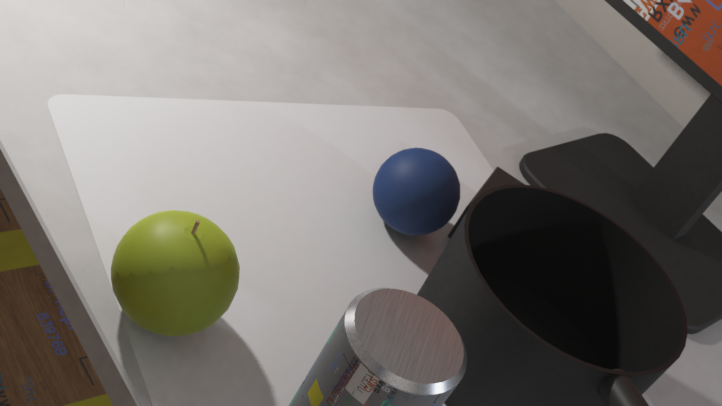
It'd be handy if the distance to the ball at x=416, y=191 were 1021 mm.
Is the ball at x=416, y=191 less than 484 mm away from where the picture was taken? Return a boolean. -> false
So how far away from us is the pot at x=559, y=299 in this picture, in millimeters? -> 815
